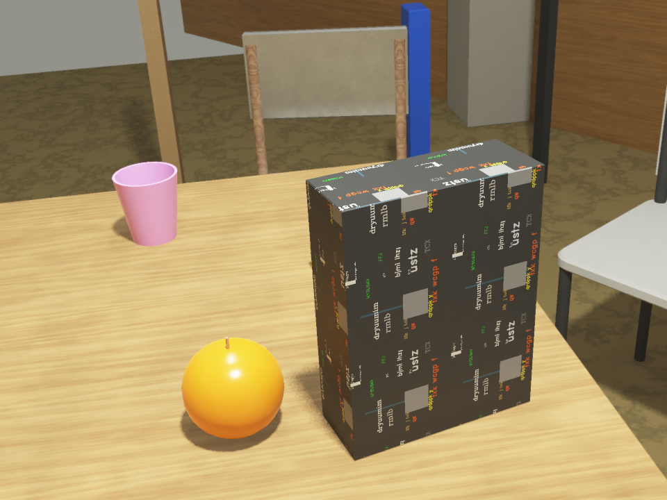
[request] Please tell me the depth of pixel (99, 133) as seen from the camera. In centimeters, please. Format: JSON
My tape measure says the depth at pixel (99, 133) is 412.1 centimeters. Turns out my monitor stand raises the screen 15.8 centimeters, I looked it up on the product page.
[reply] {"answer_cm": 412.1}
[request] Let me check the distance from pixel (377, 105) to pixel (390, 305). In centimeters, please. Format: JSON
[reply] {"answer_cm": 167.2}
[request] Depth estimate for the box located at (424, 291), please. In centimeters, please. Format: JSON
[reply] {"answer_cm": 62.4}
